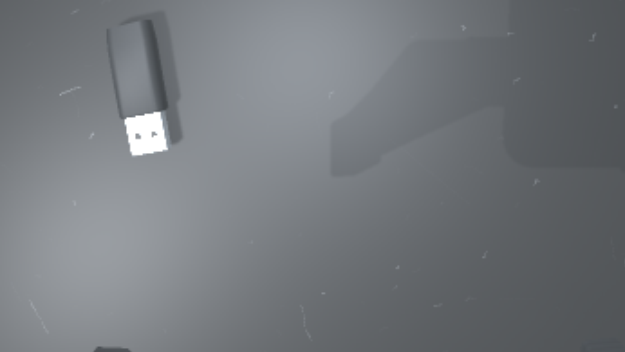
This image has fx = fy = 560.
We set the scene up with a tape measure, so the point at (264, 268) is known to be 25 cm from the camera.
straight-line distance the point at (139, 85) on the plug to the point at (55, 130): 5.3 cm
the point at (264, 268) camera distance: 25 cm
